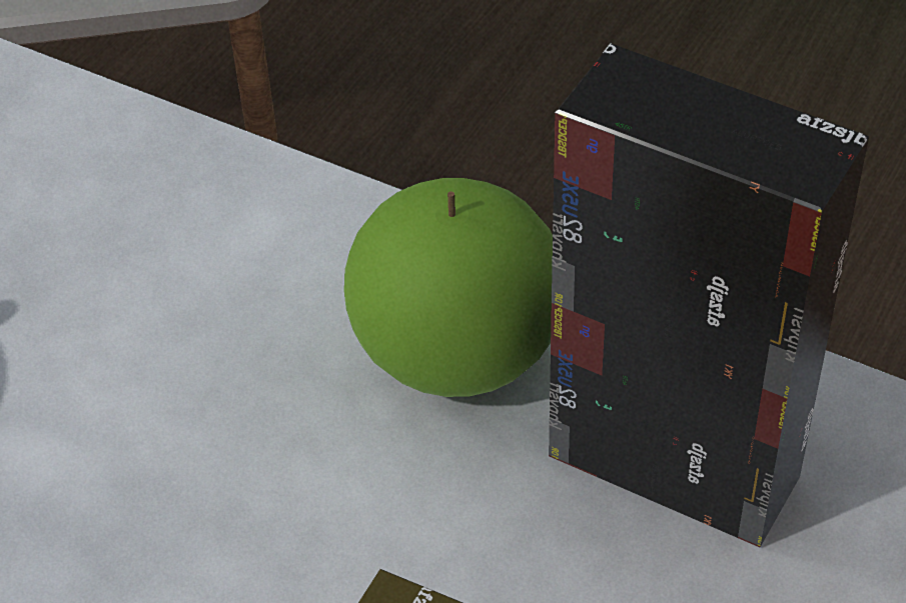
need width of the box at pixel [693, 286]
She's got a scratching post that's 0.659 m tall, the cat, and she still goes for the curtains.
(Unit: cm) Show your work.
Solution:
Depth ≈ 58.6 cm
Edge pixels: (552, 268), (830, 324)
Span in pixels = √((830 − 552)² + (324 − 268)²) = 284 px
Focal length ≈ 1800 px
True span = depth × span in pixels / focal length = 58.6 × 284 / 1800 = 9.2 cm
